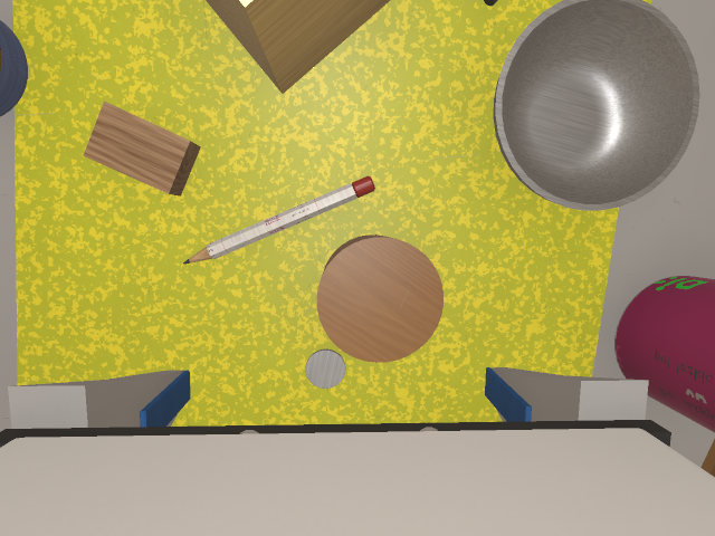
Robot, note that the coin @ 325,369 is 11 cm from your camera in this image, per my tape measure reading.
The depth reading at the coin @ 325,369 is 11 cm.
